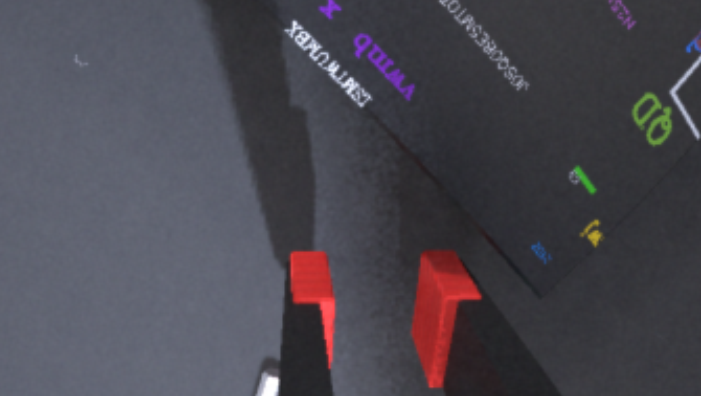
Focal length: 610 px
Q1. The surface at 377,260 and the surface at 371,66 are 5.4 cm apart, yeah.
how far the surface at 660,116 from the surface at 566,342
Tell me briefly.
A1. From the surface at 660,116 to the surface at 566,342 it is 6.9 cm.

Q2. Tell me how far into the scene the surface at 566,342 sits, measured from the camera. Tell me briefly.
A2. The z-distance from the camera to the surface at 566,342 is 14.4 cm.

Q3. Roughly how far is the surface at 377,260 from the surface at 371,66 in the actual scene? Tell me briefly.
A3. Measured point to point, the surface at 377,260 and the surface at 371,66 are 5.4 cm apart.

